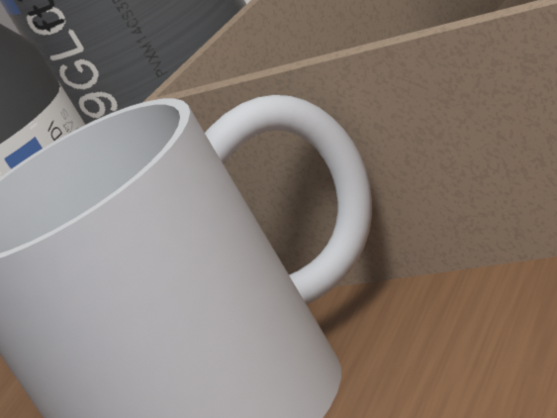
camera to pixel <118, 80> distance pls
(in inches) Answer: 24 in
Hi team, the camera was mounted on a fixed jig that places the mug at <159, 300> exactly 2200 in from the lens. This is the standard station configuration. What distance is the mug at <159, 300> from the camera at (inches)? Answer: 2200 in can't be right. It looks like about 17.7 in.
